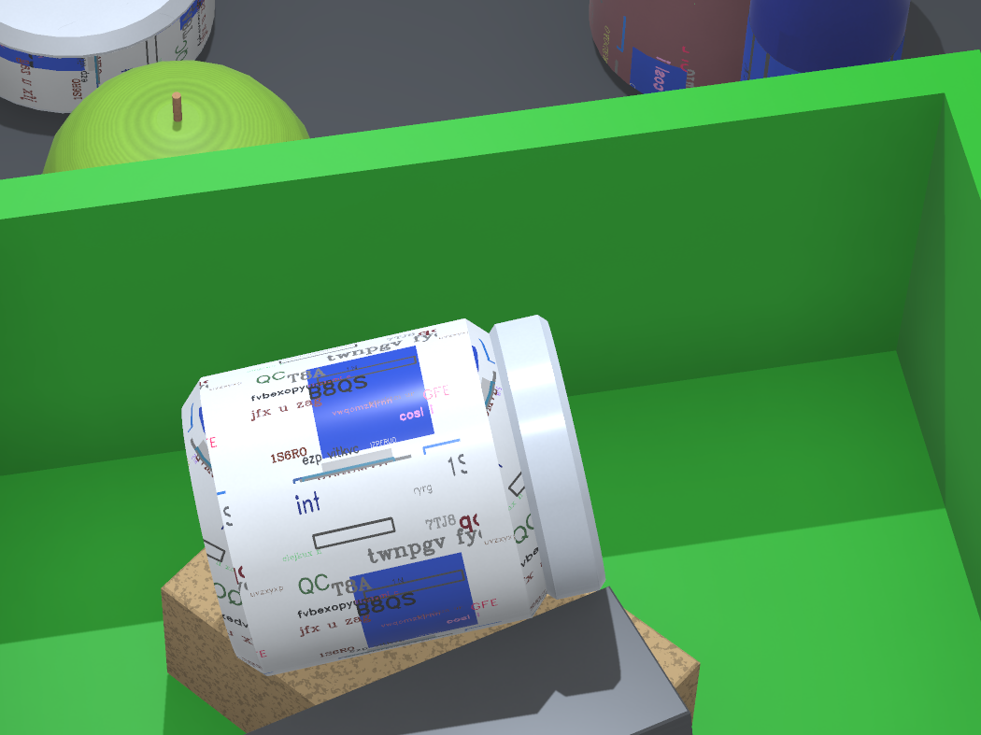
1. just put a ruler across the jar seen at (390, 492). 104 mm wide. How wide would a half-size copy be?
That would be 52 mm.
